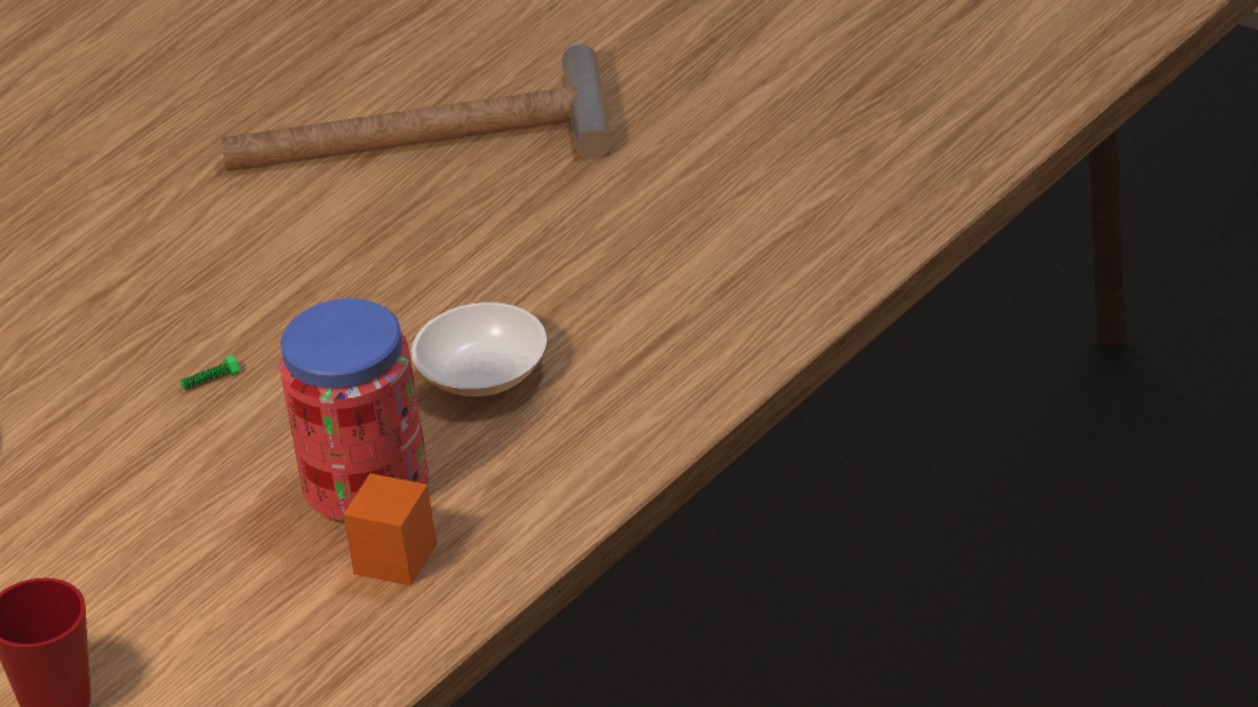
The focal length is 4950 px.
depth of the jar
3.32 m

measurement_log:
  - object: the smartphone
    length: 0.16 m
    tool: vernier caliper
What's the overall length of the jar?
0.12 m

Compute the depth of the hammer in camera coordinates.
3.7 m

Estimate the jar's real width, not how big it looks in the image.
0.09 m

